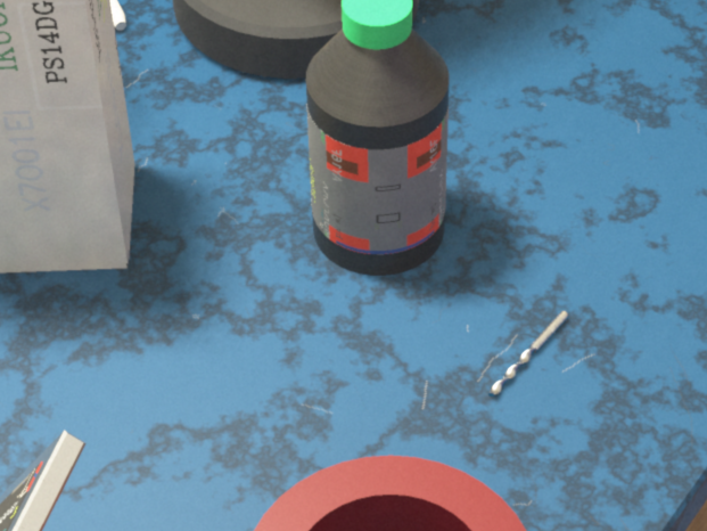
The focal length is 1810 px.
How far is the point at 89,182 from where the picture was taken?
Approximately 81.6 centimeters.
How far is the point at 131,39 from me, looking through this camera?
Approximately 97.1 centimeters.
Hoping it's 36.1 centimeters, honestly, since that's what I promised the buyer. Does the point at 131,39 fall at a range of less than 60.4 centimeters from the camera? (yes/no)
No.
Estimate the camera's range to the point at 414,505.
Approximately 71.5 centimeters.
